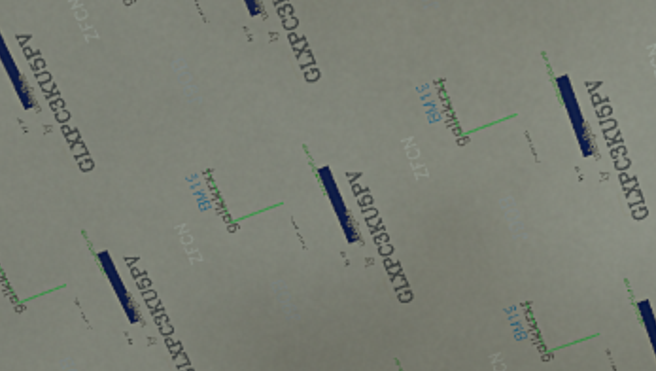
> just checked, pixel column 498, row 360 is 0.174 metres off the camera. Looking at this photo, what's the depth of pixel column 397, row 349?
Measured from the camera, pixel column 397, row 349 is 0.175 metres away.
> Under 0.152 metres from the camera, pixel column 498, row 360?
No.
